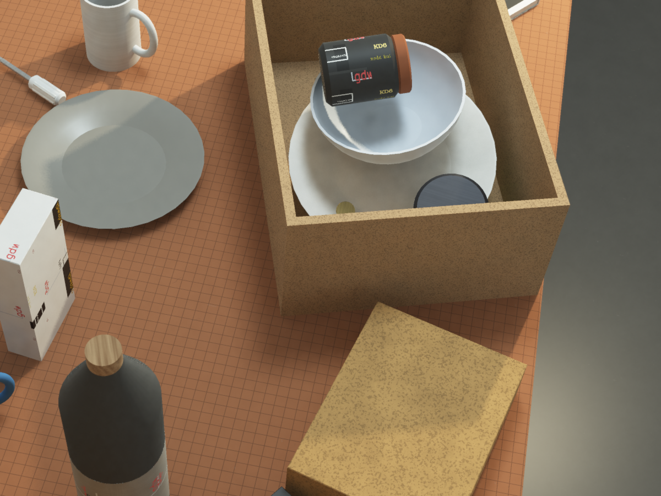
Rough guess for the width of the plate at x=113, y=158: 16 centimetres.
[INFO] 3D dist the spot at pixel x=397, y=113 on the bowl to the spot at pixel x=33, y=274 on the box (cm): 49
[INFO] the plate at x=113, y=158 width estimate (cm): 21.7
